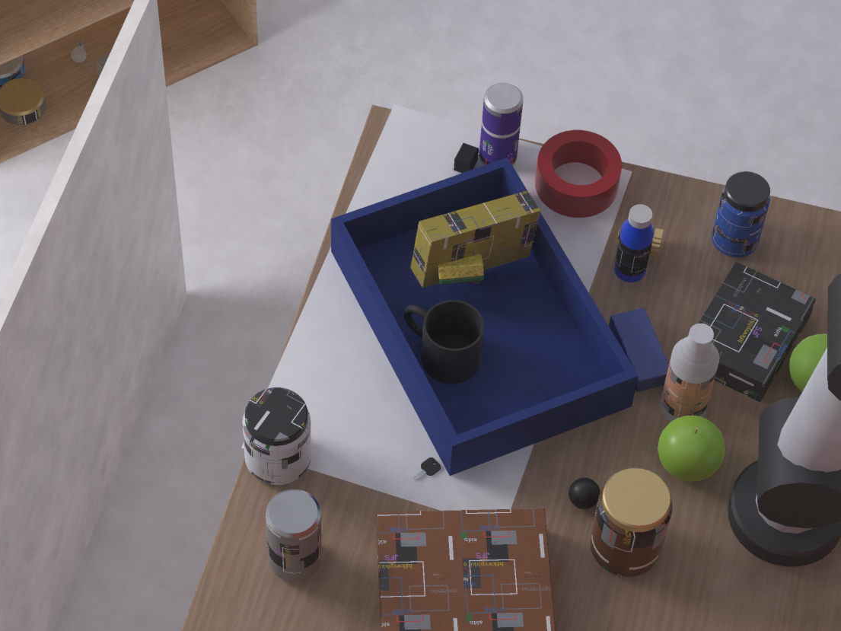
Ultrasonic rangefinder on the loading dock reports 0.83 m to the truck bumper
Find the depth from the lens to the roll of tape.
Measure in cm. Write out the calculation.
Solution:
Real size ≈ 11.3 cm
Opposite edges: (537, 166), (618, 180)
Apparent size = √((618 - 537)² + (180 - 166)²) = 82 px
Focal length ≈ 2190 px
Distance from the camera = focal length × real size / apparent size = 2190 × 11.3 / 82 = 301.8 cm
